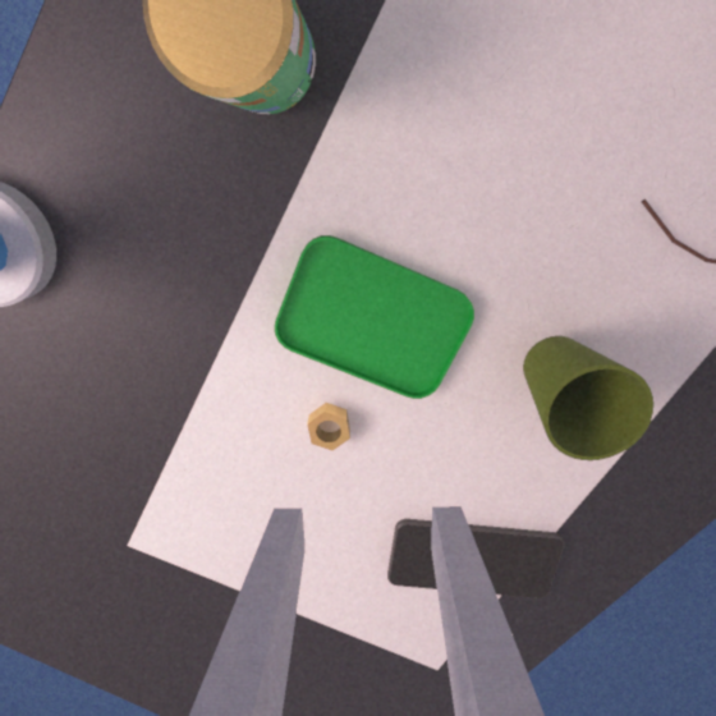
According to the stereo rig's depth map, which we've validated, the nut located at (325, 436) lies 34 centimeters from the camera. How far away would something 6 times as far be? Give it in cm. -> 204 centimeters
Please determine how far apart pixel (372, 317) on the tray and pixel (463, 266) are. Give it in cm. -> 6.1 centimeters
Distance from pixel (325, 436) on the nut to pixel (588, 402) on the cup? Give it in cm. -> 16.4 centimeters
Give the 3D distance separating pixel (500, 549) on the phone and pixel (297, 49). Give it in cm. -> 33.5 centimeters
